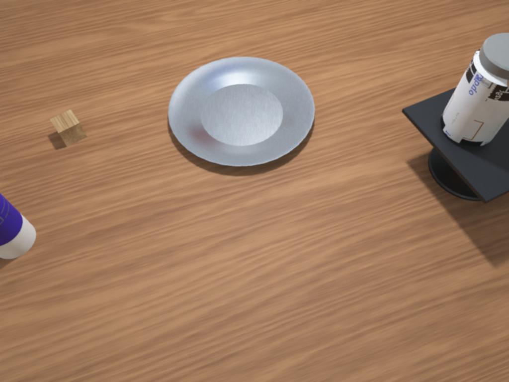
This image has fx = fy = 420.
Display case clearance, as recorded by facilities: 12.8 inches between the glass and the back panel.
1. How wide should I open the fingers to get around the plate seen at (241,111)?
It's about 9.7 inches across.
